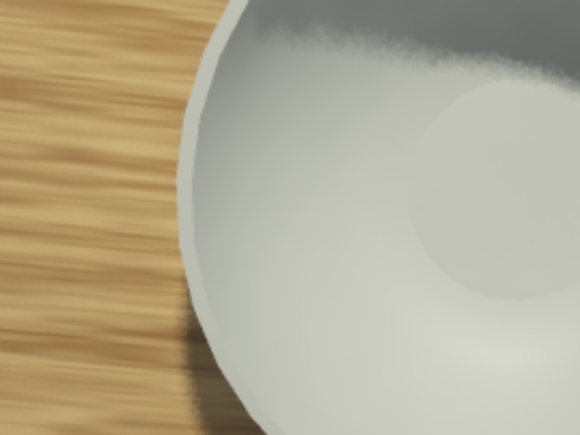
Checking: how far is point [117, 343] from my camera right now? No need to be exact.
Somewhere near 22 cm.
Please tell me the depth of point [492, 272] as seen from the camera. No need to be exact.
Depth: 19 cm.
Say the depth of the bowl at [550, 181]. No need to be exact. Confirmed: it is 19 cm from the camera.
It's 19 cm away.
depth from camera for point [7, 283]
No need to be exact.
Depth: 22 cm.
